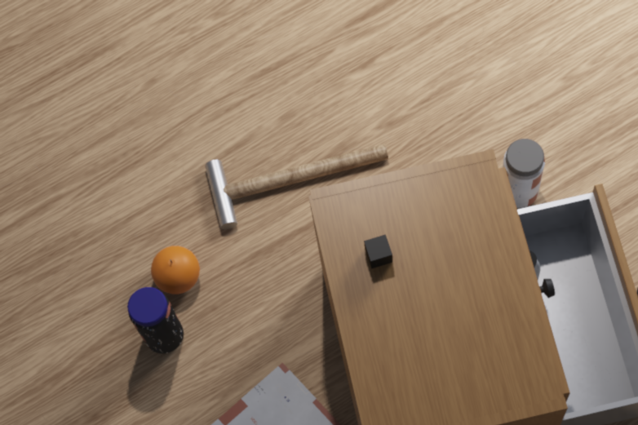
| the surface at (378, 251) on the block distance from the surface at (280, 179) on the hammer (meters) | 0.42 |
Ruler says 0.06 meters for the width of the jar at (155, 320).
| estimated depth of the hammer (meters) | 2.24 |
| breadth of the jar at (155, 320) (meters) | 0.06 |
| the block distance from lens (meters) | 1.86 |
